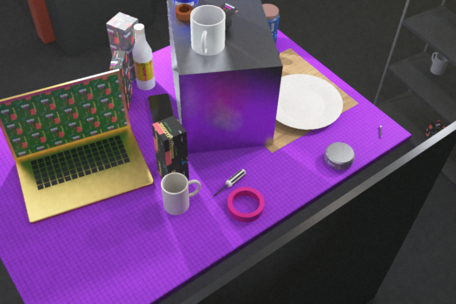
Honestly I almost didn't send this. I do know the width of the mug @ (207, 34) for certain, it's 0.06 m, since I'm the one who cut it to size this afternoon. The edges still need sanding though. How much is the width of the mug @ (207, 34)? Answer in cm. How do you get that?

True size ~ 6.0 cm, as given
There's nothing to calculate: the width is 6.0 cm.
